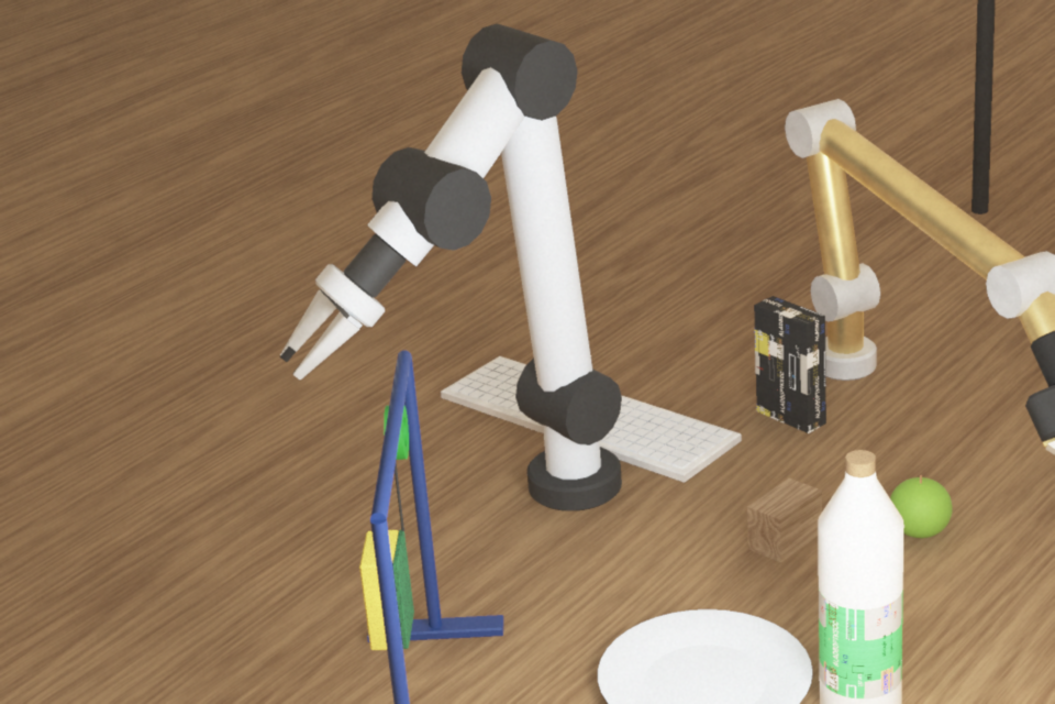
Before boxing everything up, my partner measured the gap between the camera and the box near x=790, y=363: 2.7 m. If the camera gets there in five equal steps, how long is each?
It works out to 0.54 m.
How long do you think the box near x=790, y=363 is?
0.17 m.
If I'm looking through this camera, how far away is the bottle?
The camera is 2.07 m from the bottle.
